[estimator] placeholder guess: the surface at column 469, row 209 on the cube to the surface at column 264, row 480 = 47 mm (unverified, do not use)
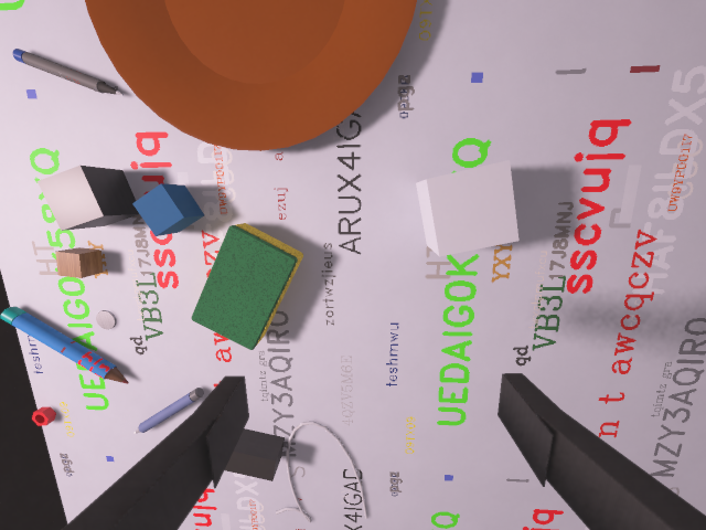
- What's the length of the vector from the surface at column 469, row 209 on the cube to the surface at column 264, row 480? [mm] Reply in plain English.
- About 333 mm, straight-line.
